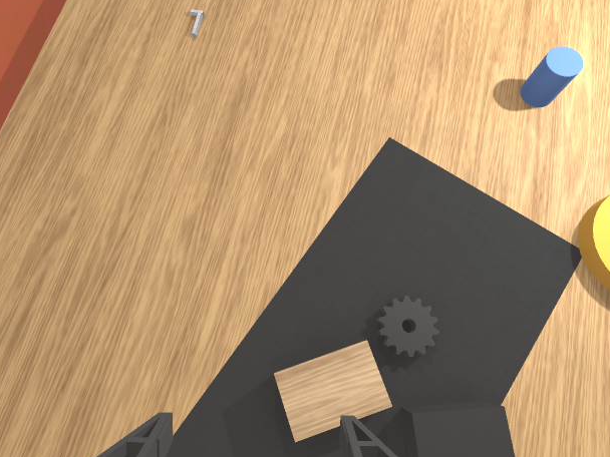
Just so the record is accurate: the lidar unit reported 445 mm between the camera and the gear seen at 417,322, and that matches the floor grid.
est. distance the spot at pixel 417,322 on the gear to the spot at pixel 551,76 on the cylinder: 321 mm
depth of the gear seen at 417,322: 445 mm
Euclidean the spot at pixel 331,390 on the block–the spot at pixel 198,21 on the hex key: 510 mm
